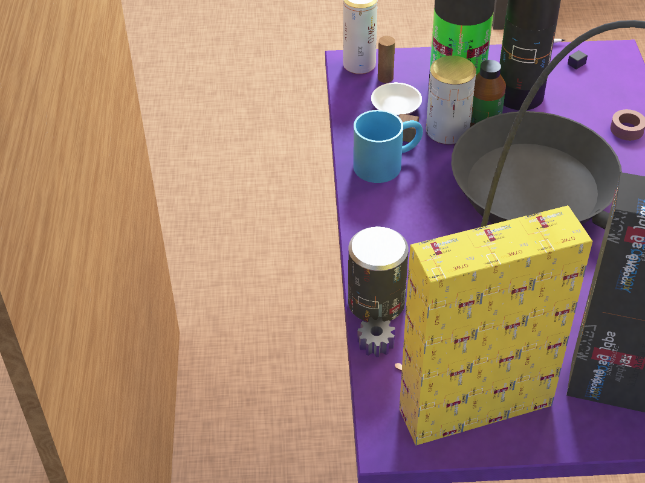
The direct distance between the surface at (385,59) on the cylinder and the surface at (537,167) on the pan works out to 1 foot.
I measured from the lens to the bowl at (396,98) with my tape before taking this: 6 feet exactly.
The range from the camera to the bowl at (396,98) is 6 feet.
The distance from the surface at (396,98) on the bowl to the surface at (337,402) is 3 feet.
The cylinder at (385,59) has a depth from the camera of 6 feet.
